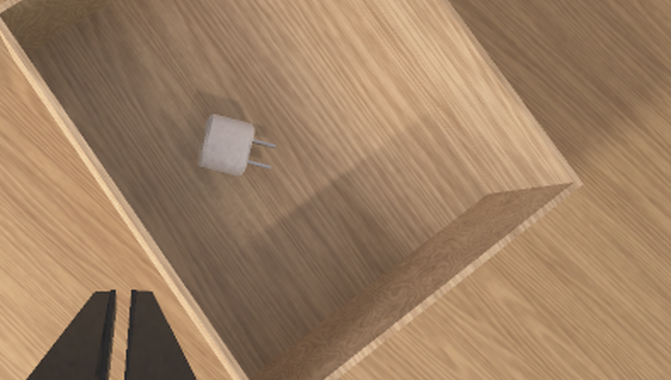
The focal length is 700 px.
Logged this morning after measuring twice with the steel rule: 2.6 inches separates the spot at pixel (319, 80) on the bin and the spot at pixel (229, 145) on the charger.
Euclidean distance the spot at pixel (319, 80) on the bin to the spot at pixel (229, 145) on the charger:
2.6 inches
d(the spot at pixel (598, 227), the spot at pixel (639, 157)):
1.8 inches
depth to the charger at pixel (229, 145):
12.9 inches
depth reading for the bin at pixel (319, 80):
14.4 inches
